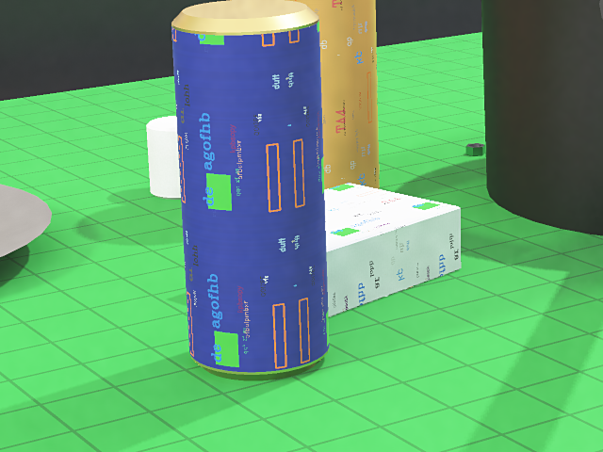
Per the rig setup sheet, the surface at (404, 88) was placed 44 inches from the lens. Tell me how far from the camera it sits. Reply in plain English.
The surface at (404, 88) has a depth from the camera of 44 inches.
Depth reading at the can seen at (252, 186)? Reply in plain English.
The range from the camera to the can seen at (252, 186) is 23.3 inches.
